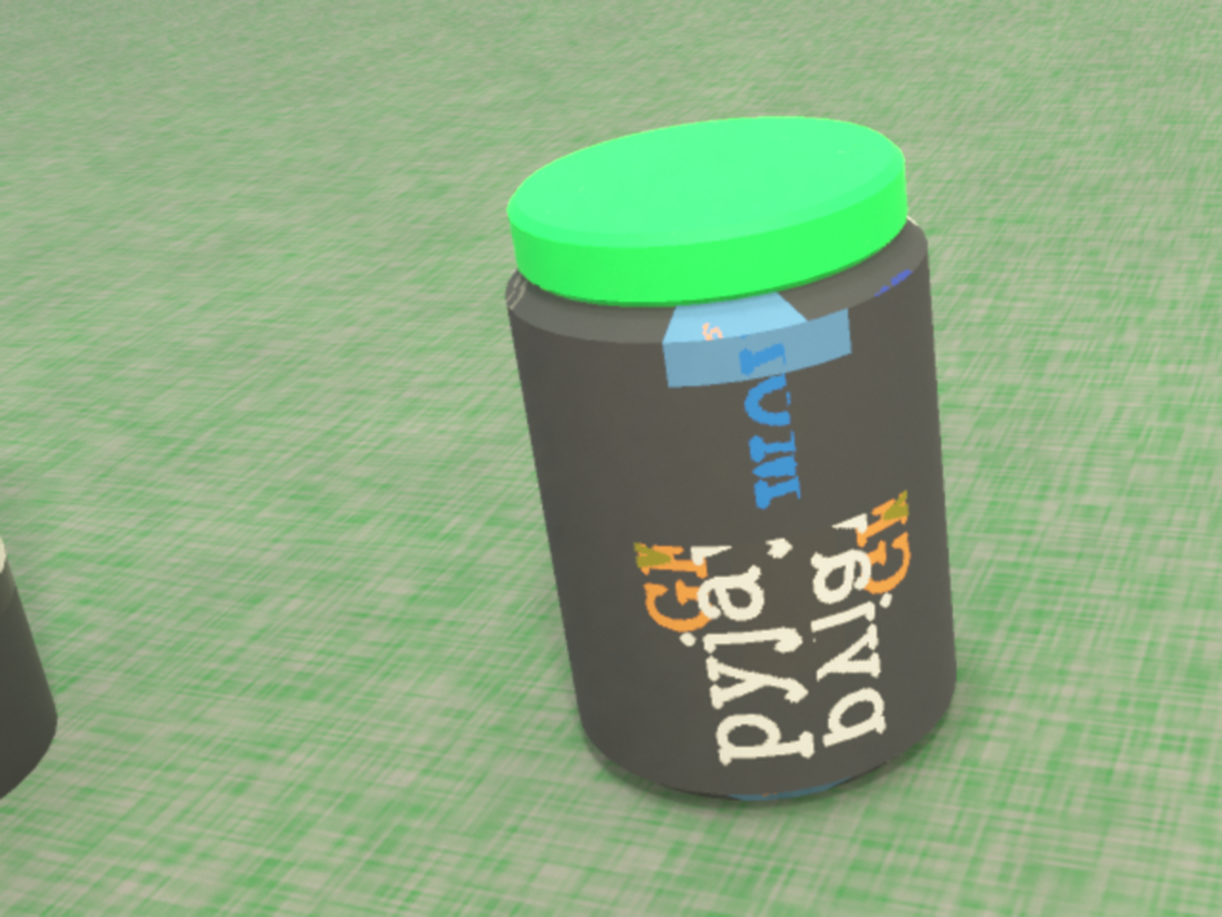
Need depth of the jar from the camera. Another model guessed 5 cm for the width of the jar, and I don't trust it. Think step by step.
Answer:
True size ~ 8.6 cm
Edge pixels: (537, 479), (940, 442)
Size in the image = sqrt((940 - 537)**2 + (479 - 442)**2) = 405 px
Focal length ~ 1750 px
Distance from the camera = focal length * true size / size in the image = 1750 * 8.6 / 405 = 37.2 cm
